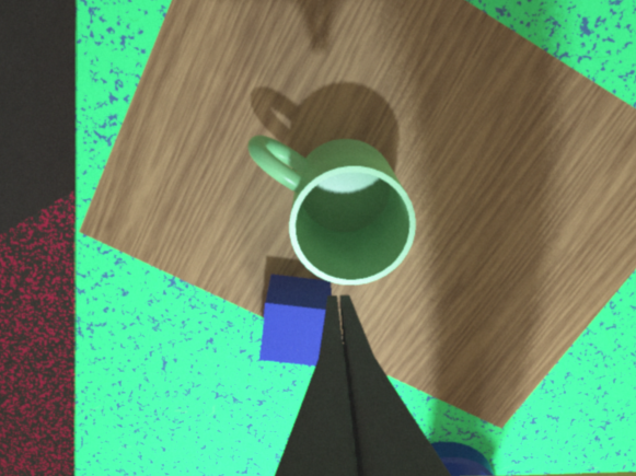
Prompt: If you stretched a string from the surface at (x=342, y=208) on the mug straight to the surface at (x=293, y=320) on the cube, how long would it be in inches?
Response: roughly 3.2 in

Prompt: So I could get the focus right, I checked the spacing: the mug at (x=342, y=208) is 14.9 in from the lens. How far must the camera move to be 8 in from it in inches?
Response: 6.9 in

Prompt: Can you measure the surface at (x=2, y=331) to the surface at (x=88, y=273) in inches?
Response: roughly 56.3 in

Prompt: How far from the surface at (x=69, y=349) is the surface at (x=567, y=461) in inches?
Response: roughly 59.6 in

